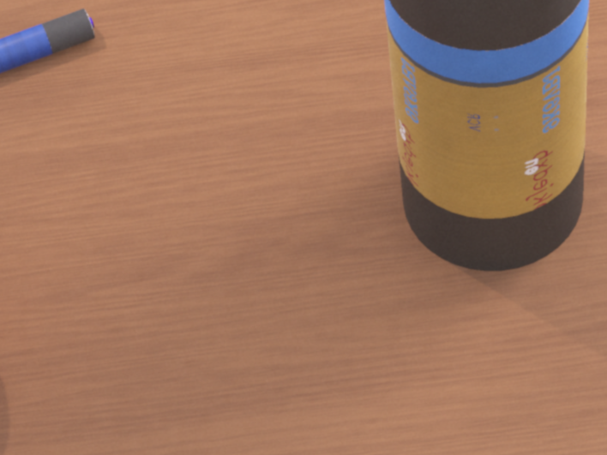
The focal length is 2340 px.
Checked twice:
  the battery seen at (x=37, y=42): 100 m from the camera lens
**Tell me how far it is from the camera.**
I think there's been a mix-up: it looks like 103.5 cm, not 100 m.

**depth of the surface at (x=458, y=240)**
approximately 95.2 cm

